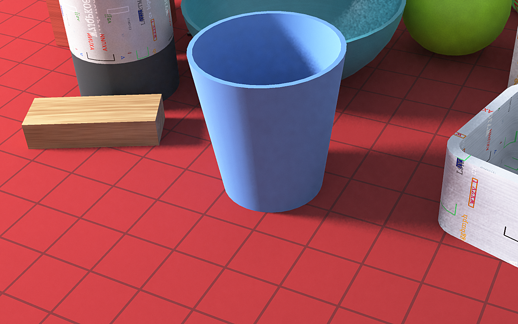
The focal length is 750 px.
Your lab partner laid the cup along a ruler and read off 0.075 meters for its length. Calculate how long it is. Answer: 0.075 meters
